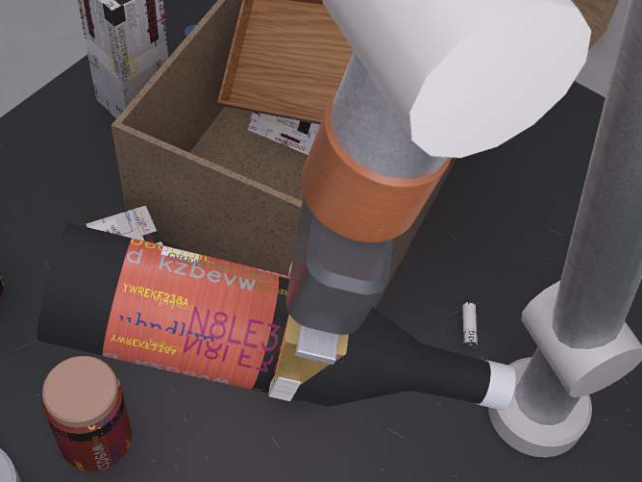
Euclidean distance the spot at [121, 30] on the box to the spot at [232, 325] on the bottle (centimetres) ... 57.9
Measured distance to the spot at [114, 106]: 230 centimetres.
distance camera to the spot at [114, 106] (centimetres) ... 230
